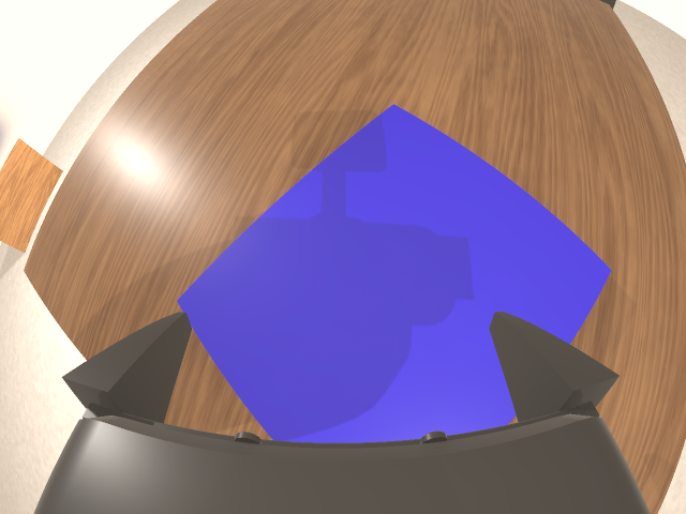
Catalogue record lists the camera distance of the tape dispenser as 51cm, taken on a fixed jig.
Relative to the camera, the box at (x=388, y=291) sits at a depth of 17.9cm.
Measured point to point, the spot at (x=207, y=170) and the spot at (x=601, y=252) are 35.9cm apart.
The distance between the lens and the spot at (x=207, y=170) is 27.2cm.
